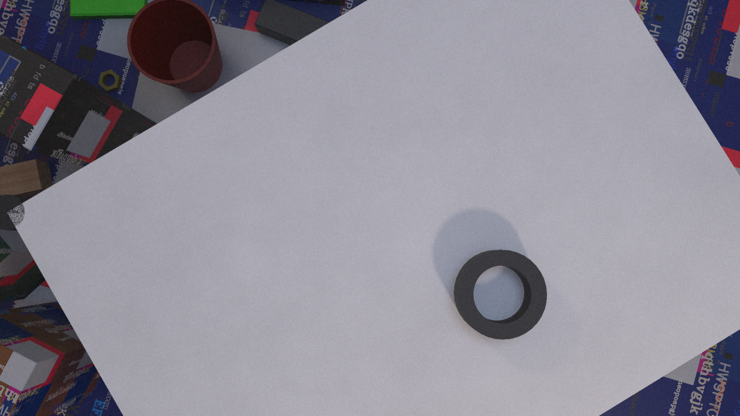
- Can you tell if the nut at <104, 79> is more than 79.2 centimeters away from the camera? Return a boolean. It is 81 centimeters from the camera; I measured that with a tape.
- True
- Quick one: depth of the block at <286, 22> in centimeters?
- Along the camera's viewing axis, the block at <286, 22> is 78.8 centimeters out.
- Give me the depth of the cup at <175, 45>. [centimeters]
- The camera sees the cup at <175, 45> at a depth of 80.7 centimeters.
